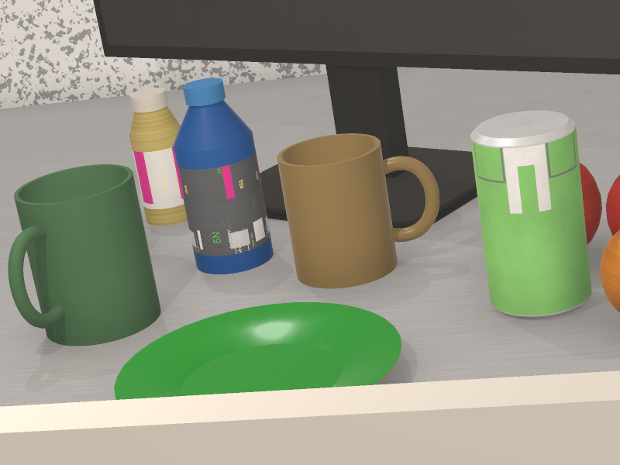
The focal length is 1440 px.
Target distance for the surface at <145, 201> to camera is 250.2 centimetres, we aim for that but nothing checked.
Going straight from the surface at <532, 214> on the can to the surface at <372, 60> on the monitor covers 31.3 centimetres.
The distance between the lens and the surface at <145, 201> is 121.5 centimetres.
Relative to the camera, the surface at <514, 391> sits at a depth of 45.4 centimetres.
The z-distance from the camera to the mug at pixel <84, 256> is 97.1 centimetres.
